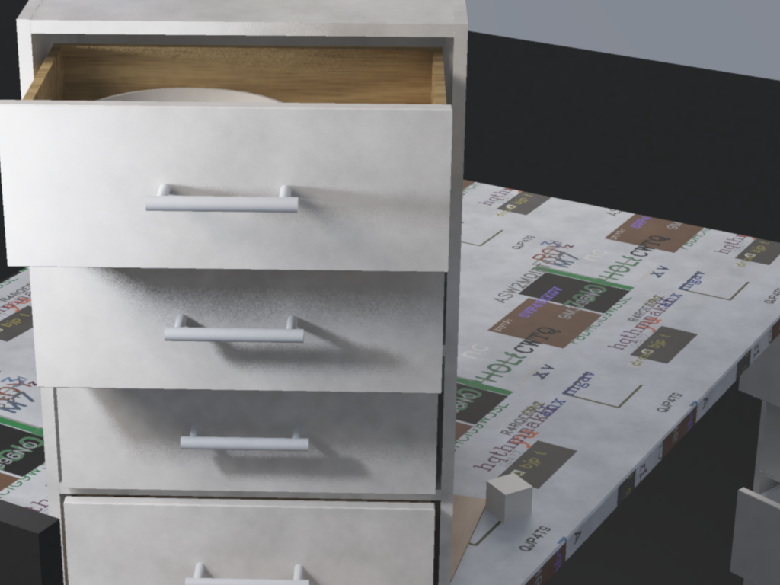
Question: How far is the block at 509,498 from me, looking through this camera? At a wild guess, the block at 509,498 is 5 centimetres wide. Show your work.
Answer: Physical size ≈ 4.5 cm
Edge pixels: (486, 497), (532, 499)
Size in pixels = √((532 − 486)² + (499 − 497)²) = 46 px
Focal length ≈ 1980 px
Distance = focal length × physical size ÷ size in pixels = 1980 × 4.5 ÷ 46 = 193.7 cm
